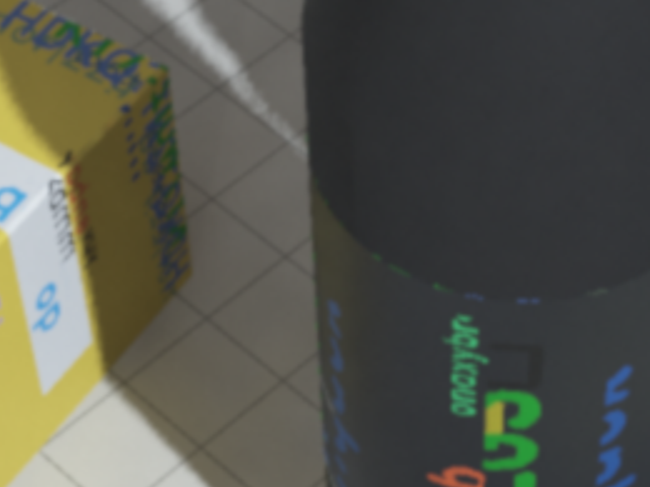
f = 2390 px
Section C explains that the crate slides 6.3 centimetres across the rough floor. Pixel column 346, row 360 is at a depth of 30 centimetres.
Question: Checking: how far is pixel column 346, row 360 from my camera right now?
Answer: No need to estimate: it's 30 centimetres.

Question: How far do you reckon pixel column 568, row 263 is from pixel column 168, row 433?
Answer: Straight line: 12.8 centimetres.

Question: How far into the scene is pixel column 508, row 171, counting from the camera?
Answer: It's 25.5 centimetres away.

